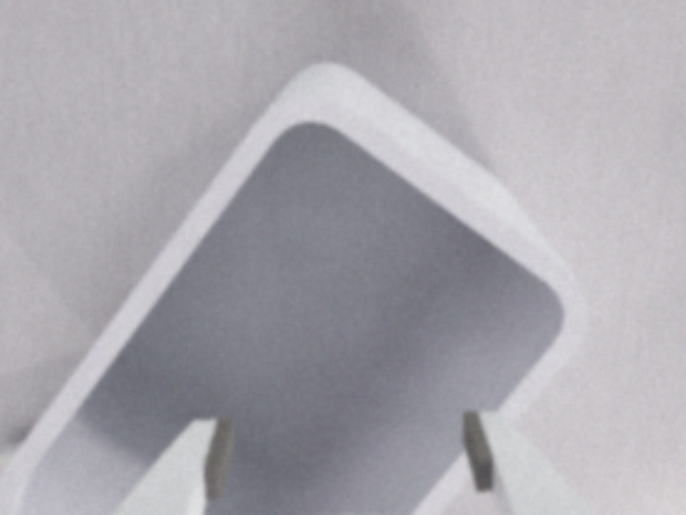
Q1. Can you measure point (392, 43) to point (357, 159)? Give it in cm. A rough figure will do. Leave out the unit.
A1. 3

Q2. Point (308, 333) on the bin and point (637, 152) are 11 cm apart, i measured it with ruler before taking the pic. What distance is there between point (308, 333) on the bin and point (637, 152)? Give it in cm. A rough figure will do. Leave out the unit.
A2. 11

